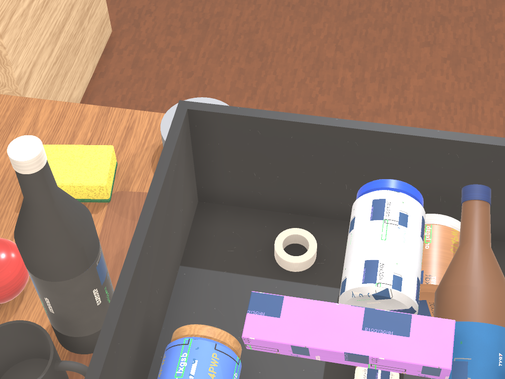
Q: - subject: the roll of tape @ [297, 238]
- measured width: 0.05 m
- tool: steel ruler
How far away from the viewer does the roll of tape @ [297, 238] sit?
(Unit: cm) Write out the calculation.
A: Real span = 5.0 cm, as given
Opposite edges: (274, 249), (316, 249)
Span in pixels = 316 - 274 = 42 px
Focal length ~ 790 px
Depth = focal length * real span / span in pixels = 790 * 5.0 / 42 = 94.0 cm
